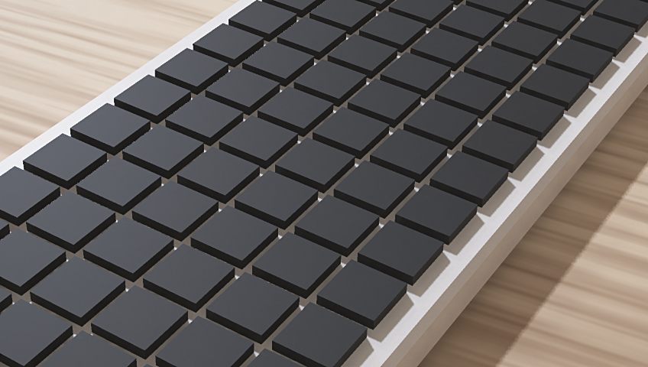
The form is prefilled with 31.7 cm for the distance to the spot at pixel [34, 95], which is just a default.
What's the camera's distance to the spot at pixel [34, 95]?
Around 39.7 cm.
